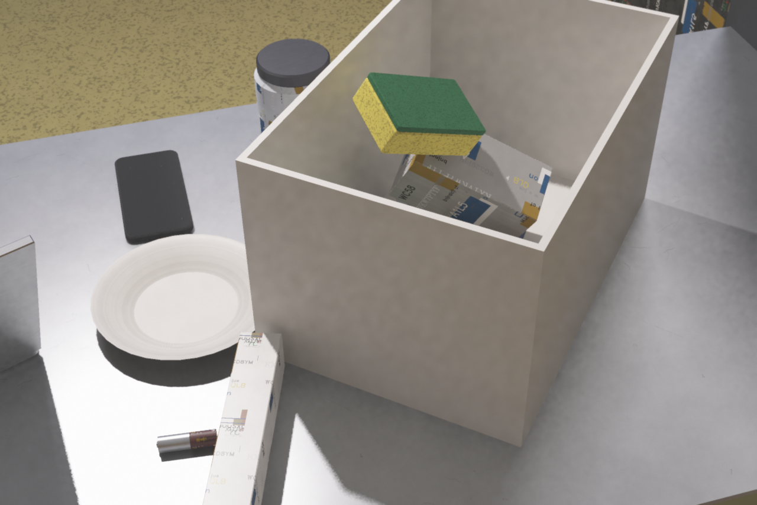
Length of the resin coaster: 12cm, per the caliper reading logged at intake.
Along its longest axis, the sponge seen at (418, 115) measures 11cm.
